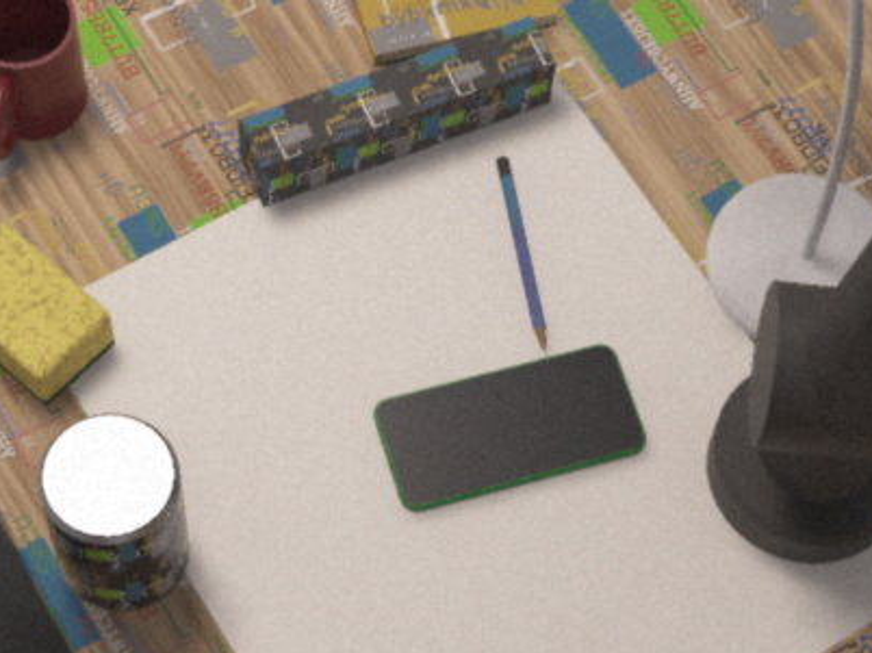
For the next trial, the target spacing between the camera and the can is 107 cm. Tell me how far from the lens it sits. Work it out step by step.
Real span ~ 7.1 cm
Opposite edges: (47, 529), (182, 495)
Apparent span = sqrt((182 - 47)**2 + (529 - 495)**2) = 139 px
Focal length ~ 2360 px
Depth = focal length * real span / apparent span = 2360 * 7.1 / 139 = 120.5 cm
